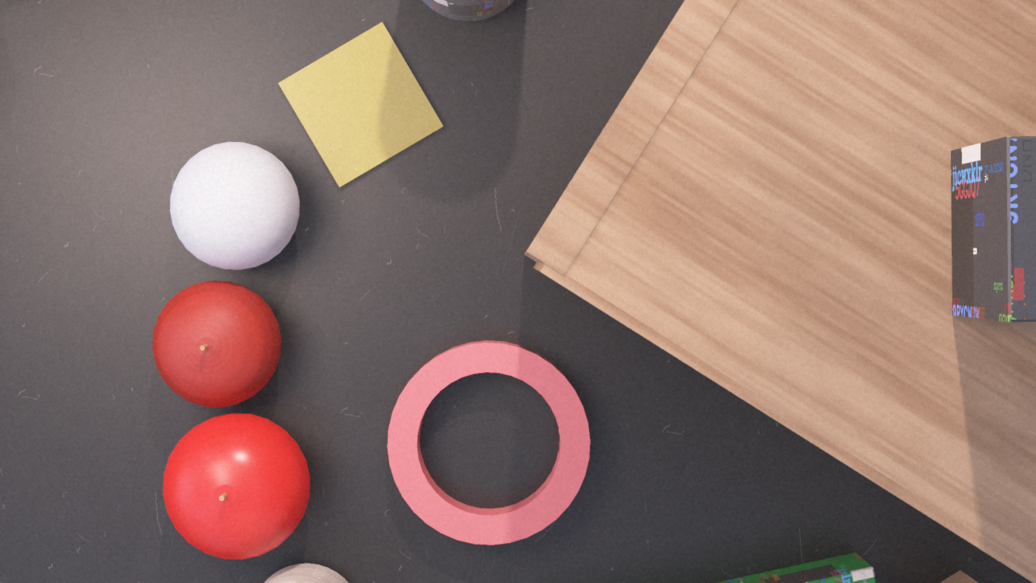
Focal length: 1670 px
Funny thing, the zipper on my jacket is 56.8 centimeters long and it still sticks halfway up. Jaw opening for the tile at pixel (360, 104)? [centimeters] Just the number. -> 6.4
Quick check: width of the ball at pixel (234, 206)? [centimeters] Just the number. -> 6.5
